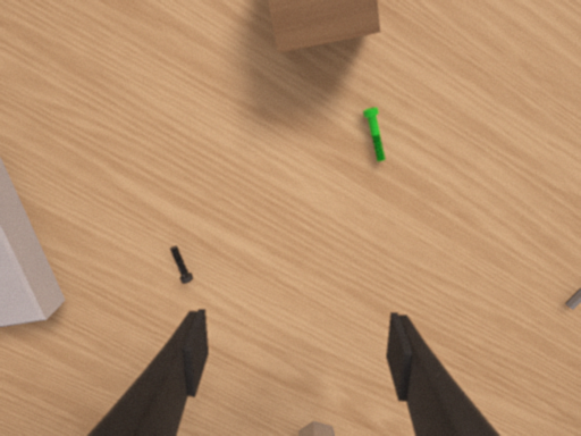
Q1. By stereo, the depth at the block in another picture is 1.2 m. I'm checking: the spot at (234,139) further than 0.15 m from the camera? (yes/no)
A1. yes

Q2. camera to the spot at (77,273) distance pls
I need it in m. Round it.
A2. 0.21

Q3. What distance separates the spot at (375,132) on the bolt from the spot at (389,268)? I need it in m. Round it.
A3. 0.07

